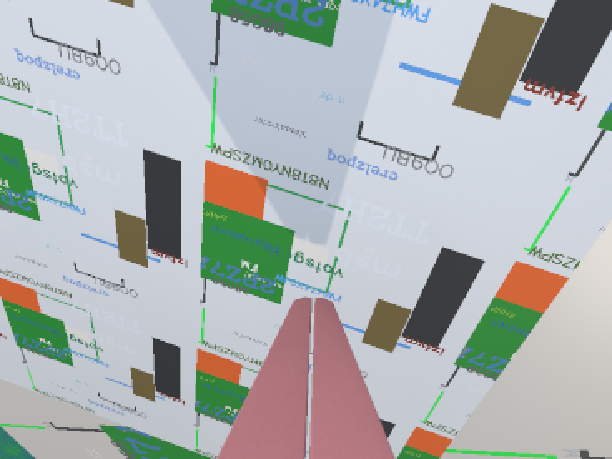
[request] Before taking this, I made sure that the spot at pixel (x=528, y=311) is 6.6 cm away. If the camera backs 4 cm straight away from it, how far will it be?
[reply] 10.6 cm.
